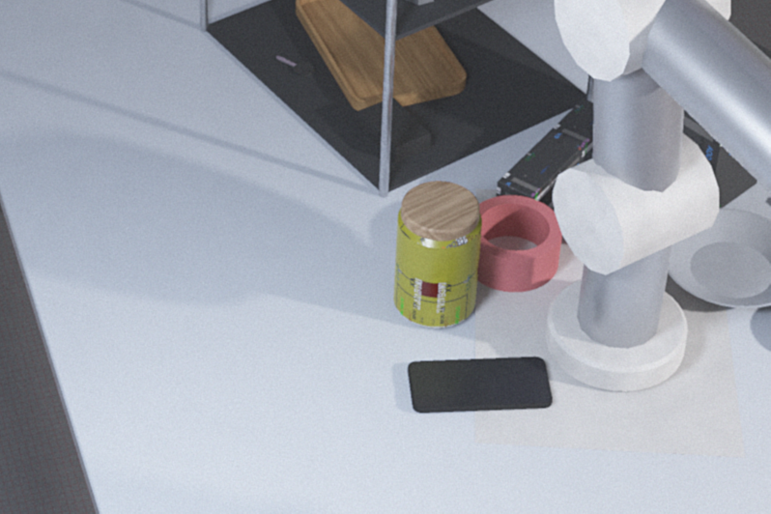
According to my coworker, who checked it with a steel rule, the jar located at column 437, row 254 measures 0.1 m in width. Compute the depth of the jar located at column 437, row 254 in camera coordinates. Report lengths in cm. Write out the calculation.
Actual size = 10.0 cm (as stated)
Endpoints: (395, 251), (478, 256)
Size in pixels = √((478 − 395)² + (256 − 251)²) = 83 px
Focal length ≈ 2070 px
Depth = focal length × actual size ÷ size in pixels = 2070 × 10.0 ÷ 83 = 249.4 cm
